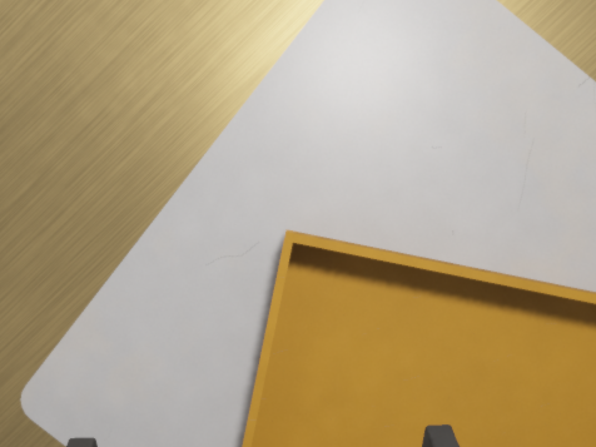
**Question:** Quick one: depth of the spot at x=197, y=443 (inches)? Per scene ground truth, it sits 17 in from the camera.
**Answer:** 17 in

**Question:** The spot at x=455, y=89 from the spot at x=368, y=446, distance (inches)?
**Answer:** 10.8 in

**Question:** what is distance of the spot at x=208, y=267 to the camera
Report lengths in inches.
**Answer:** 16.9 in

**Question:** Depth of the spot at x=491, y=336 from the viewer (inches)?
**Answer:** 16.9 in

